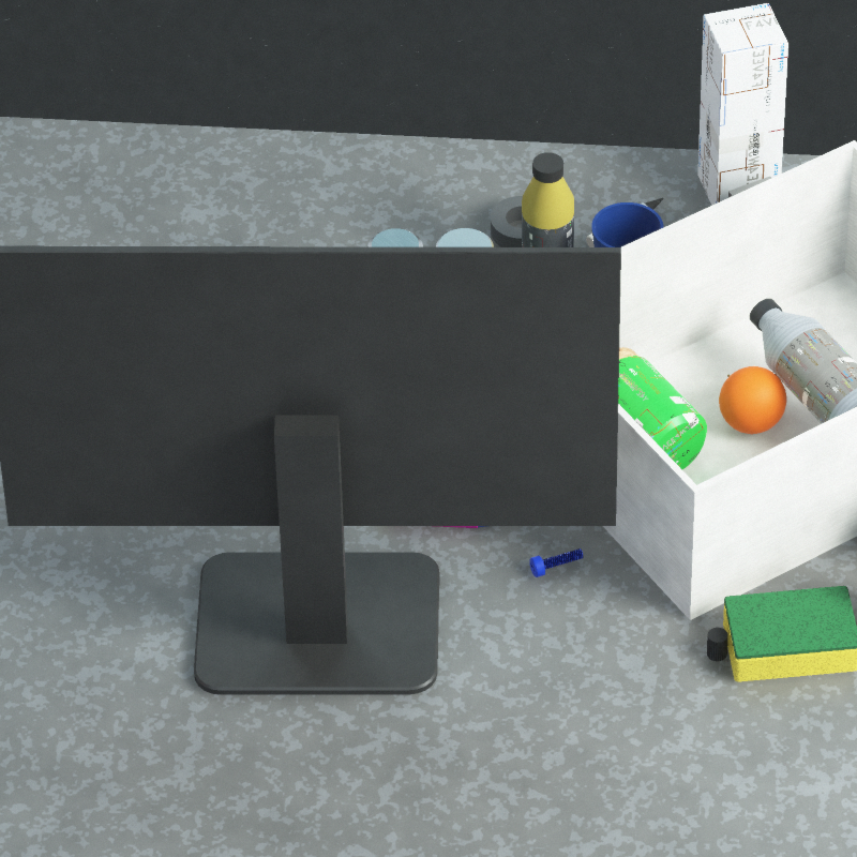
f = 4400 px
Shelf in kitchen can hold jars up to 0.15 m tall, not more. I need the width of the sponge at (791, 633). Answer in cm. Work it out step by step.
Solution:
Distance from the camera ≈ 400.1 cm
Edge pixels: (787, 590), (795, 677)
Apparent size = sqrt((795 - 787)^2 + (677 - 590)^2) = 87 px
True size = distance from the camera * apparent size / focal length = 400.1 * 87 / 4400 = 7.9 cm
